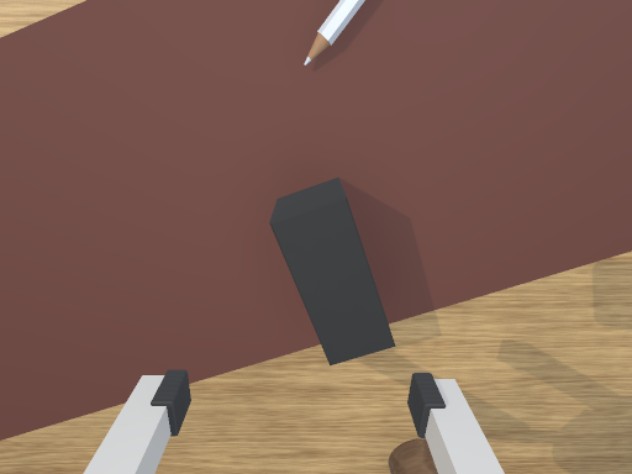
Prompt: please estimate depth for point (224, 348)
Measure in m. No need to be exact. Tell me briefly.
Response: I'd say 0.22 meters.

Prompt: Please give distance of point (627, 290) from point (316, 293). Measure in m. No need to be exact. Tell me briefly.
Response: About 0.2 meters.

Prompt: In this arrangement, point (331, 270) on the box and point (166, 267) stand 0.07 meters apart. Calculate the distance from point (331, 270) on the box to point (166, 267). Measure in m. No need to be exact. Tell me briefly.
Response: Straight line: 0.07 meters.

